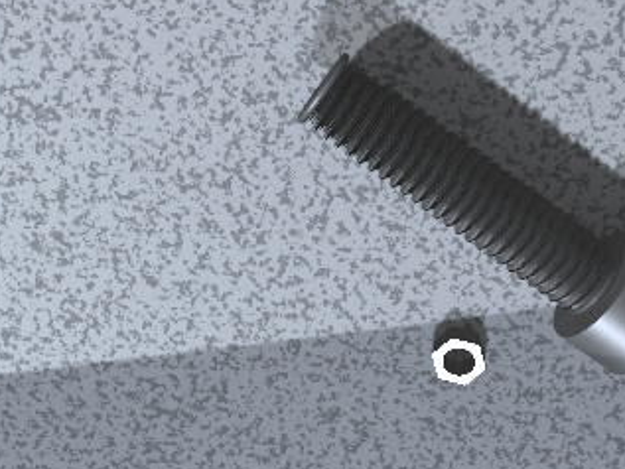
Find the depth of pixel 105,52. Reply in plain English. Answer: The camera is separated from pixel 105,52 by 0.235 m.
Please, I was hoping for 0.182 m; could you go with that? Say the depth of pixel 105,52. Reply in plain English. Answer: Pixel 105,52 sits 0.235 m from the camera.
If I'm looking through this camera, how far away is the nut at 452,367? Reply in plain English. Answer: The nut at 452,367 is at a depth of 0.255 m.
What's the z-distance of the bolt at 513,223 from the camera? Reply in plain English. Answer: The bolt at 513,223 is at a depth of 0.214 m.
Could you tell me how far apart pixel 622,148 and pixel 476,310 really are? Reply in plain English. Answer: A straight line from pixel 622,148 to pixel 476,310 would be 0.058 m long.
